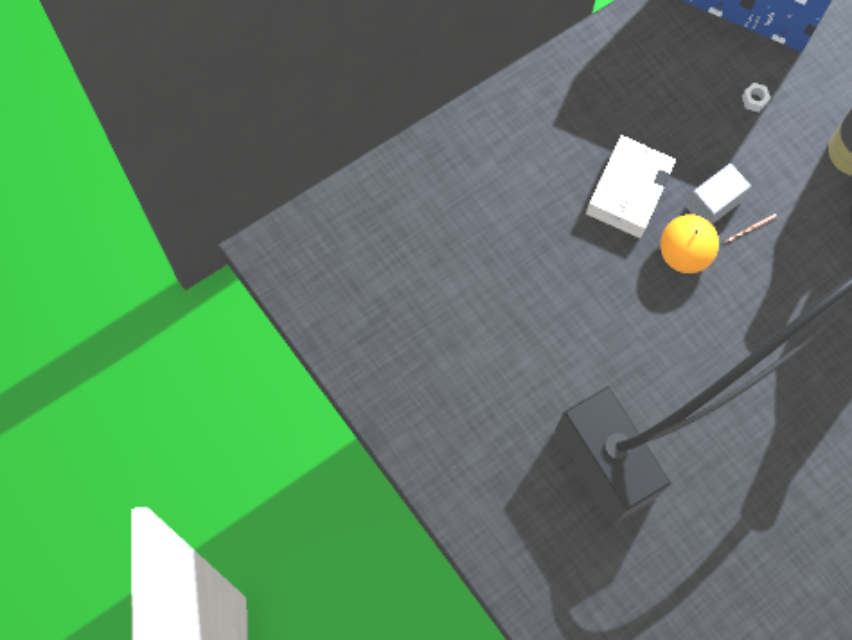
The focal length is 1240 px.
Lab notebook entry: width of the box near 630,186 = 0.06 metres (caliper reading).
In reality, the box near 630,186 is 0.06 metres wide.
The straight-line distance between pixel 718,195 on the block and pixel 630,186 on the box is 0.09 metres.
